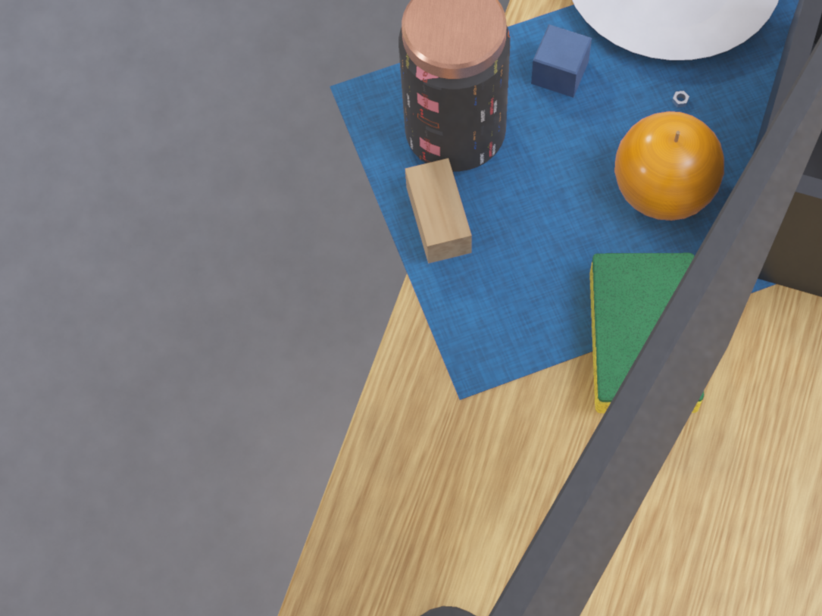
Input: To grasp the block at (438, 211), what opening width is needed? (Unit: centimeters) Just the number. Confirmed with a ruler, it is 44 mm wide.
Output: 4.4
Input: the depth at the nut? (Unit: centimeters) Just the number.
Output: 140.6
